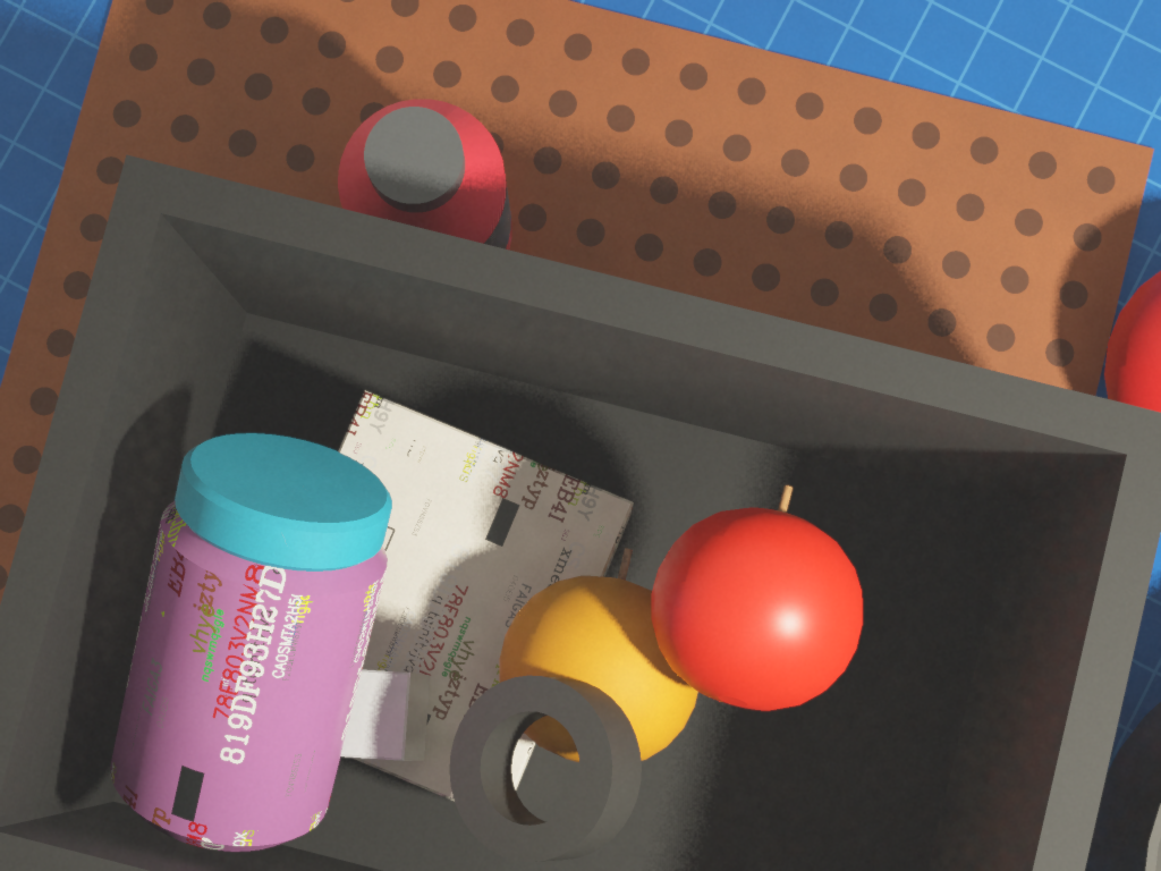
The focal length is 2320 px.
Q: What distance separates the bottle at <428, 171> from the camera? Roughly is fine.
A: ~27 in.
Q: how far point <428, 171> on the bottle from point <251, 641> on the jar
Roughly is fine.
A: ~6 in.
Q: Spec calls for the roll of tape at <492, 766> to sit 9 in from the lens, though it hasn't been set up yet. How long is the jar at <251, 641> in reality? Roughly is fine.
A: ~5 in.
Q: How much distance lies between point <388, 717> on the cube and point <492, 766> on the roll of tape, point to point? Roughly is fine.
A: ~2 in.
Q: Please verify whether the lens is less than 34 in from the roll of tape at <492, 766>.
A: Yes.
